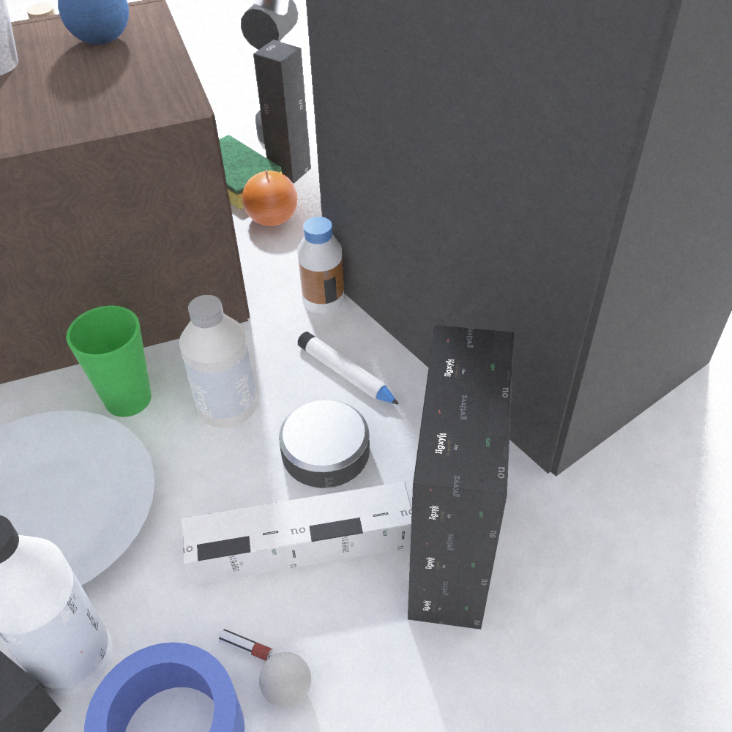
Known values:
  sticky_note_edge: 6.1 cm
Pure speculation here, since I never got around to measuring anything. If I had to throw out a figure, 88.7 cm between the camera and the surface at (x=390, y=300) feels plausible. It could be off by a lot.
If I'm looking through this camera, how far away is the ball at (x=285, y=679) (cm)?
60.8
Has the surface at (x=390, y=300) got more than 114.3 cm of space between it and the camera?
no
